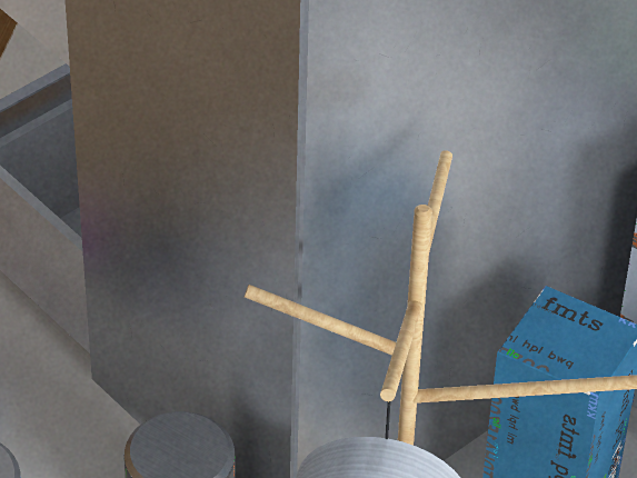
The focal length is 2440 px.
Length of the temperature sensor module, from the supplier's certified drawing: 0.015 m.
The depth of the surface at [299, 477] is 1.37 m.
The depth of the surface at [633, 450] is 1.77 m.
